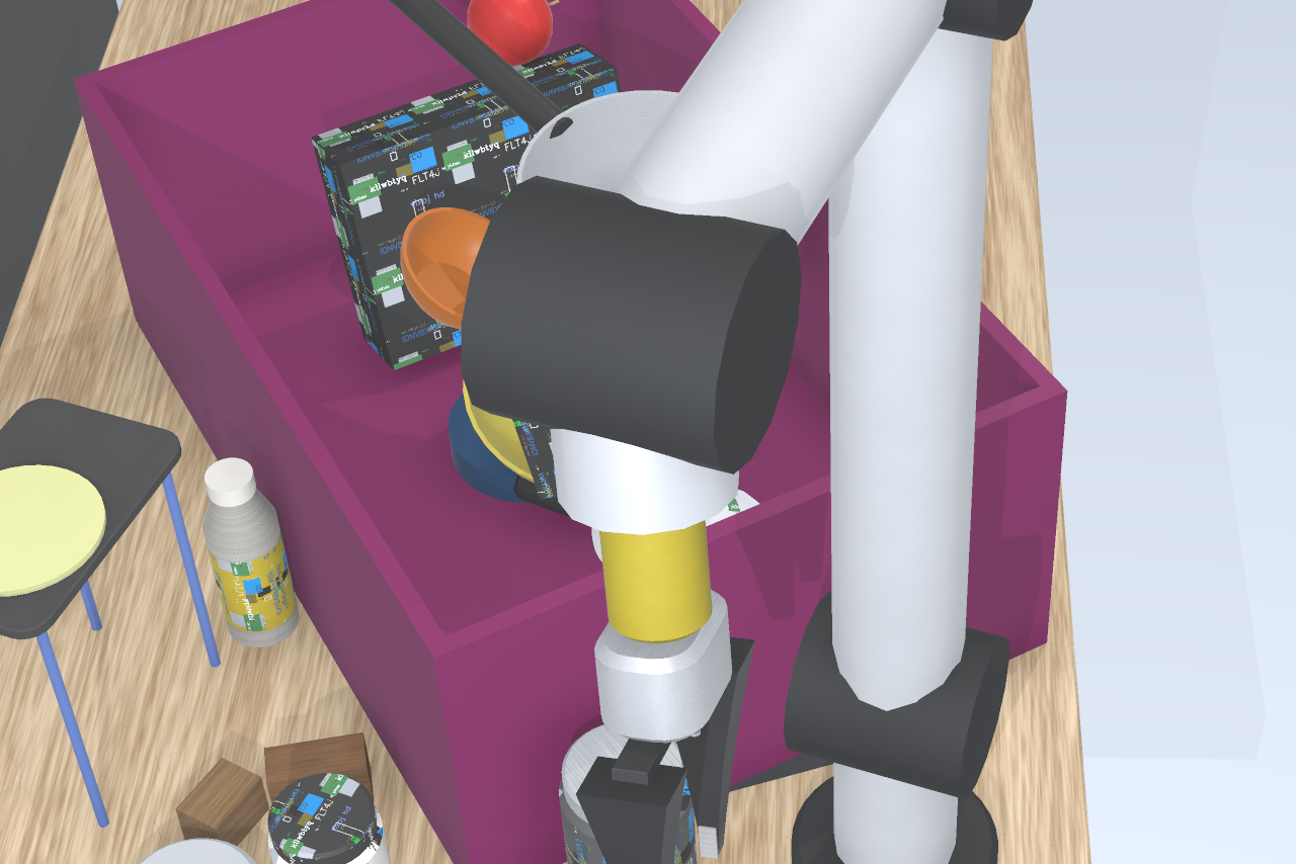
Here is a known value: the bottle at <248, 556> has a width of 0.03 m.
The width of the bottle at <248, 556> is 0.03 m.
